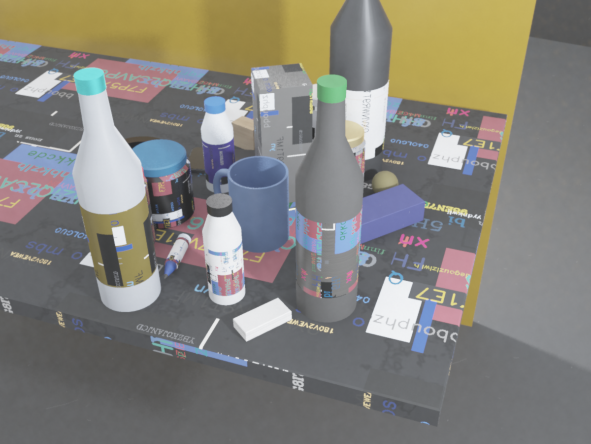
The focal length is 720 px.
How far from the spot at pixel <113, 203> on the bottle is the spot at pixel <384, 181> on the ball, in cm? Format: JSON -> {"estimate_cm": 42.6}
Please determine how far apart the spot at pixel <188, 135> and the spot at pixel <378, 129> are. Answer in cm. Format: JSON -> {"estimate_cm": 34.9}
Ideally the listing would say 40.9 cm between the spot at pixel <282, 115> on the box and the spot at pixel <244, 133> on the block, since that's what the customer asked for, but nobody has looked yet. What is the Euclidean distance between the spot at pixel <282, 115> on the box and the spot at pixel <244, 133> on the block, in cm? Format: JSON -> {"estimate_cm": 20.7}
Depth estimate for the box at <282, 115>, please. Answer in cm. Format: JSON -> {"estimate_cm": 98.2}
